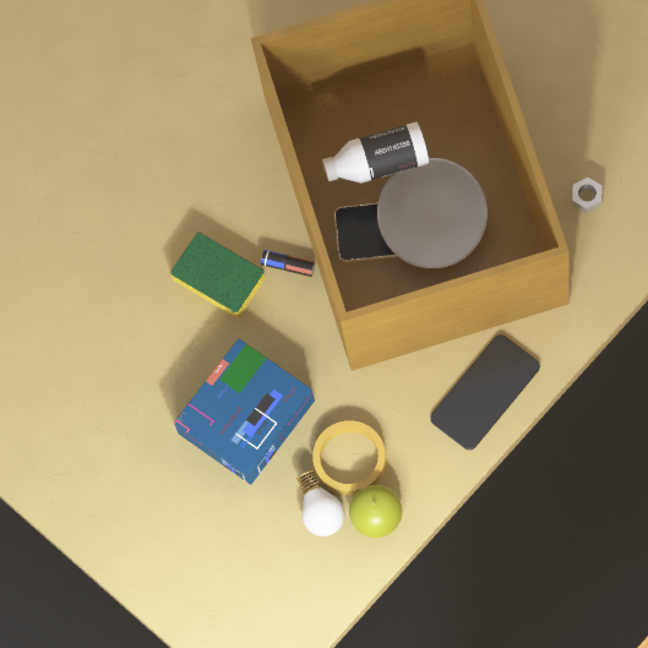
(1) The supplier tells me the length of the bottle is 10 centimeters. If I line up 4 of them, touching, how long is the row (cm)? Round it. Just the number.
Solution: 40
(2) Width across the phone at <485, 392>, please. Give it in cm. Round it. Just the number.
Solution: 5
